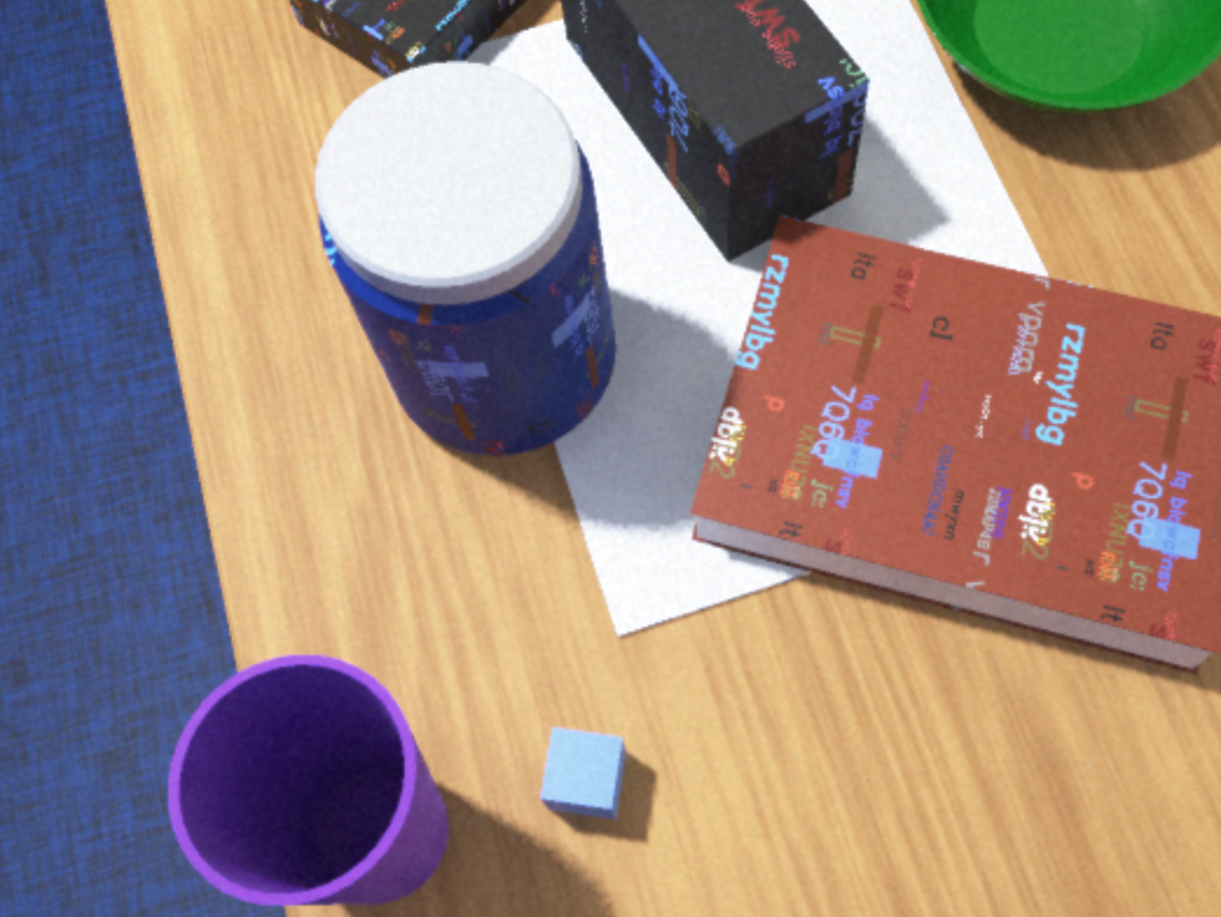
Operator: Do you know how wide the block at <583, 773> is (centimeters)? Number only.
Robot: 2.6
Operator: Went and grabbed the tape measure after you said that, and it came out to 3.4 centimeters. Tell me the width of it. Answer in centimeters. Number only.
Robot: 3.4
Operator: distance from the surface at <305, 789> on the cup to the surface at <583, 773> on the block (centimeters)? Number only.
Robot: 12.2
